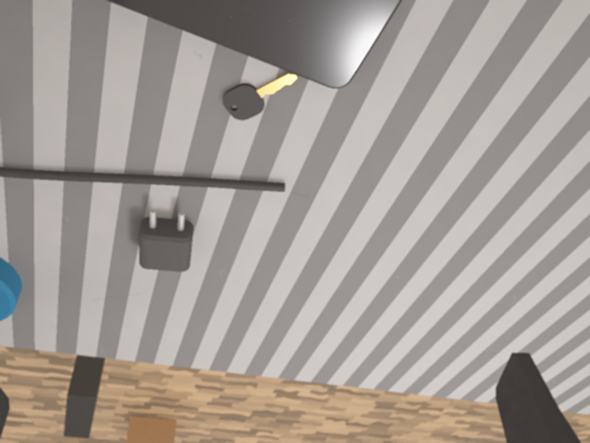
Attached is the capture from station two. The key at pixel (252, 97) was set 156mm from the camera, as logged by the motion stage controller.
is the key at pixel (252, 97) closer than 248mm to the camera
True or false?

true

